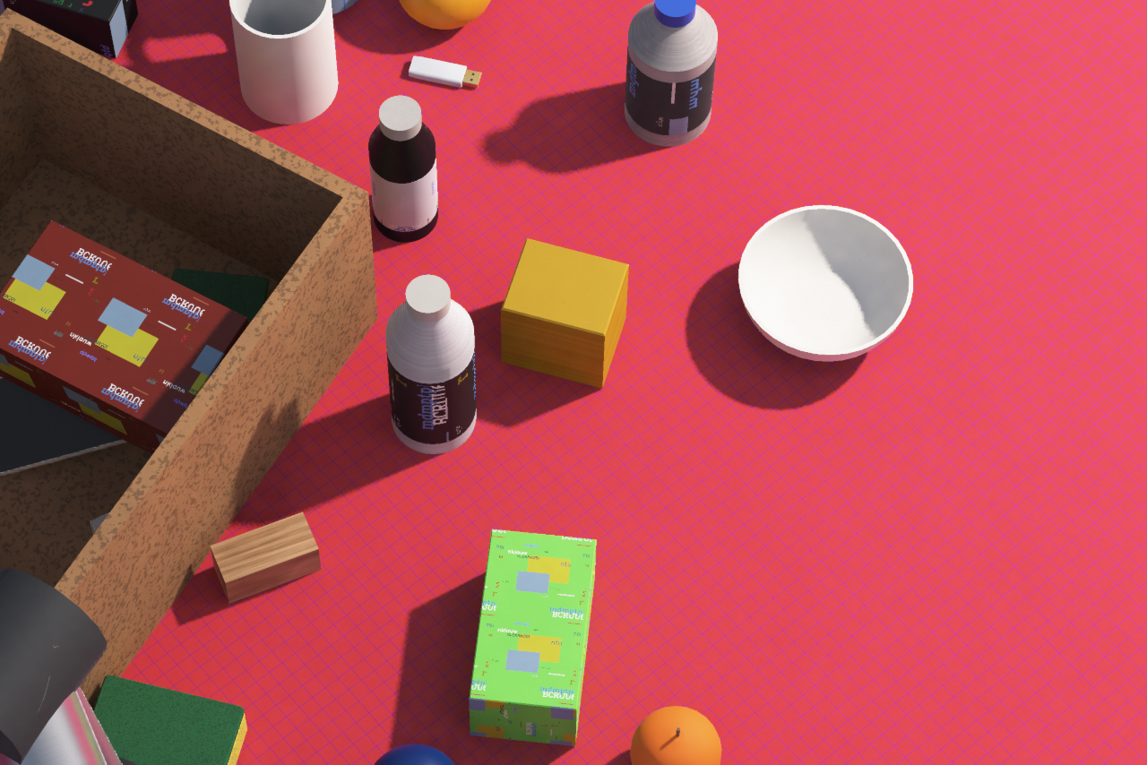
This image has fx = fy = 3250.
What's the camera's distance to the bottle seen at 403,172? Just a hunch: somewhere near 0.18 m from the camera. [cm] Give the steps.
True span: about 4.7 cm
Edge pixels: (370, 171), (436, 167)
Span in the image = sqrt((436 - 370)^2 + (171 - 167)^2) = 66 px
Depth = focal length * true span / span in the image = 3250 * 4.7 / 66 = 231.4 cm
